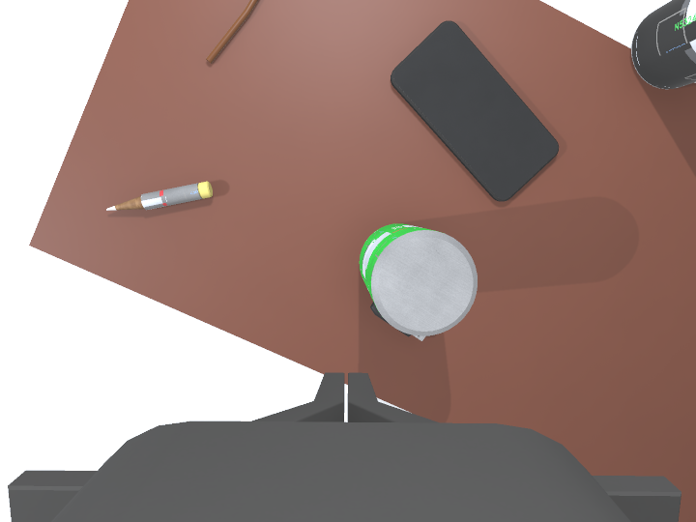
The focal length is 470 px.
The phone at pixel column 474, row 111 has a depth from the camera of 38.8 centimetres.
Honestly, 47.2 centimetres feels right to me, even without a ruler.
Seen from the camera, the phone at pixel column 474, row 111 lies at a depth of 38.8 centimetres.
